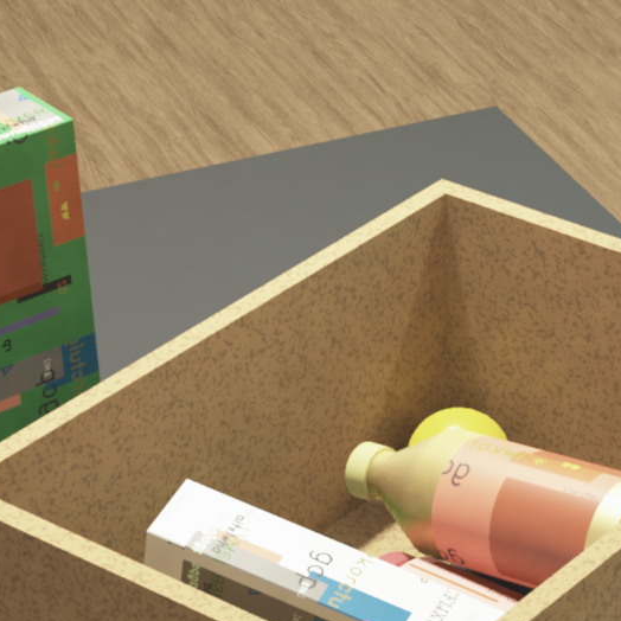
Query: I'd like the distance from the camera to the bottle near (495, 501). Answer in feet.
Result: about 4.7 ft
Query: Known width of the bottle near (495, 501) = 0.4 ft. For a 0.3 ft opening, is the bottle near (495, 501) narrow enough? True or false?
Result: false
